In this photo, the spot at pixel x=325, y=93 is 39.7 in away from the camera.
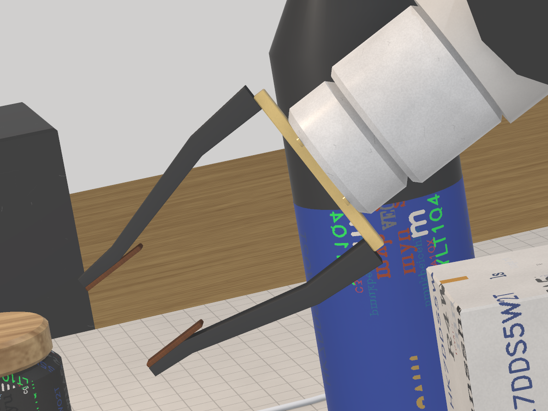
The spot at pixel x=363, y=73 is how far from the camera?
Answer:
The distance from the camera to the spot at pixel x=363, y=73 is 39.3 in.
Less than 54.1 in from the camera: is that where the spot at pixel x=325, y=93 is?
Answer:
Yep
